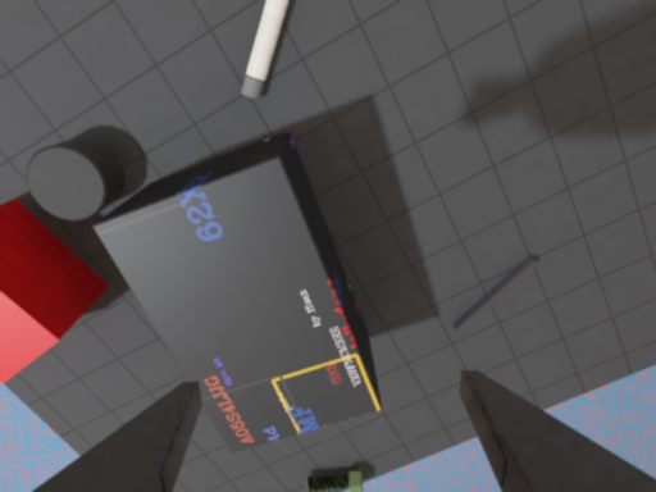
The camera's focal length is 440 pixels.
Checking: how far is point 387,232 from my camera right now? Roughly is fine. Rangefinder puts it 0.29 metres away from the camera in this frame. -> According to the information above, 0.29 metres.
